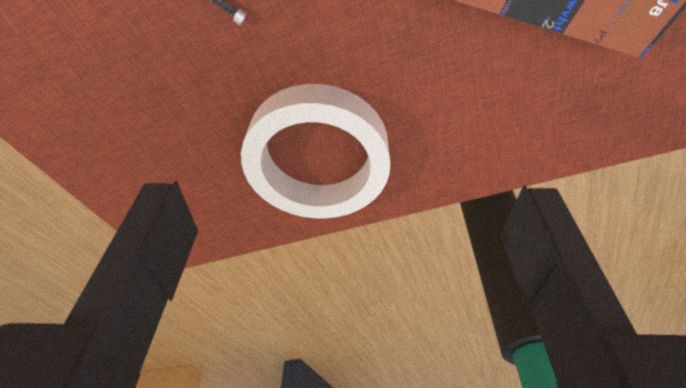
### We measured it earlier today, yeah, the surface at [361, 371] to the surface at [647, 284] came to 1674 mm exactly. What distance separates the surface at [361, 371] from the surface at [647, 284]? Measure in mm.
1674 mm

